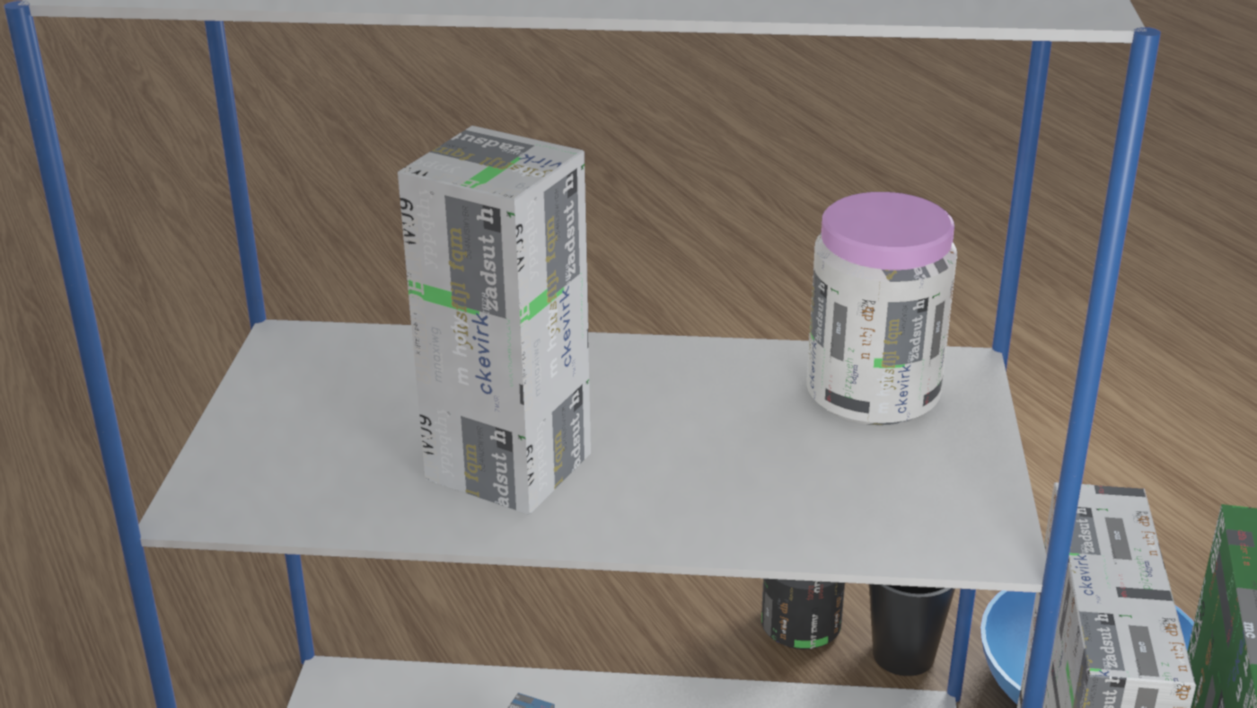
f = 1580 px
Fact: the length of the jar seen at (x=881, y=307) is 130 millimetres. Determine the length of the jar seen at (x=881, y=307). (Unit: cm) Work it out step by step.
True size = 13.0 cm (given)
There's nothing to calculate: the length is 13.0 cm.
